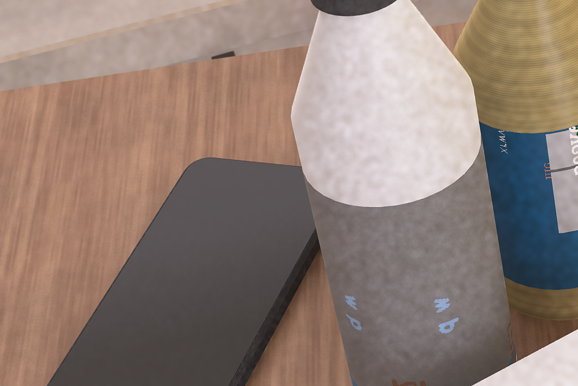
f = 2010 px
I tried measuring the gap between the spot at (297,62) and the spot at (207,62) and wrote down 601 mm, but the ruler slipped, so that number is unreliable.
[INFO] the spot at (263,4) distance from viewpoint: 2024 mm
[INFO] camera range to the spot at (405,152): 600 mm
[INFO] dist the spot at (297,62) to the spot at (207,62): 42 mm
